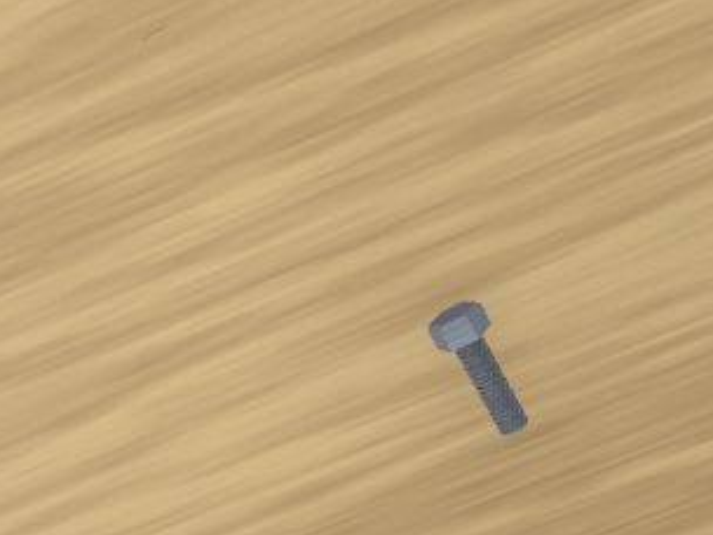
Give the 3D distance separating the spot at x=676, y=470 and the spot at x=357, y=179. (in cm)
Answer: Roughly 6.9 cm in a straight line.
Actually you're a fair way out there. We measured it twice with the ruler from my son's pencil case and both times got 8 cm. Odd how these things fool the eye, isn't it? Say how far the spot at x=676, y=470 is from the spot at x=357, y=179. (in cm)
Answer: 8 cm
